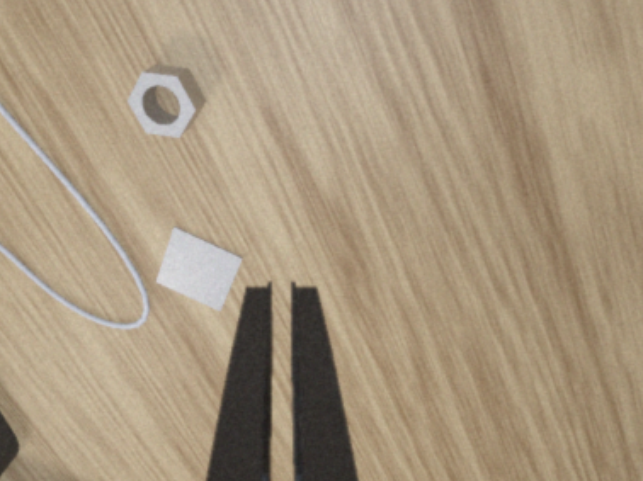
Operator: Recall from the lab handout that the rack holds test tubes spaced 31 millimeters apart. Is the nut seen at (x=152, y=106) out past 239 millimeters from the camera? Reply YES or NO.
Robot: YES
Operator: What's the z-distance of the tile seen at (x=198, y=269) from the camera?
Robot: 356 millimeters
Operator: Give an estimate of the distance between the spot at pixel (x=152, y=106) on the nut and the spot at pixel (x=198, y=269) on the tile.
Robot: 106 millimeters
